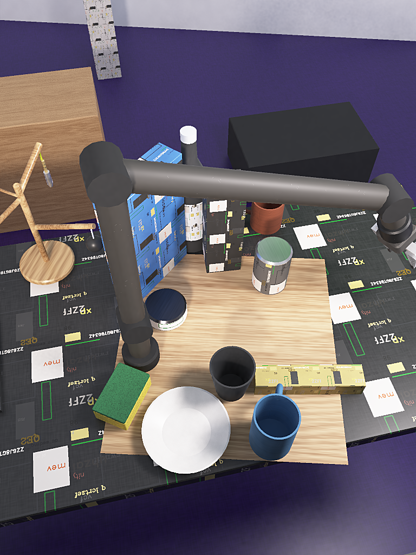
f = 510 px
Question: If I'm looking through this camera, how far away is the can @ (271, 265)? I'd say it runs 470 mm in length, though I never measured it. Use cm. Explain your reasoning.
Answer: Actual span ≈ 12.3 cm
Edge pixels: (267, 294), (276, 236)
Span in pixels = √((276 − 267)² + (294 − 236)²) = 59 px
Depth = focal length × actual span / span in pixels = 510 × 12.3 / 59 = 106.3 cm
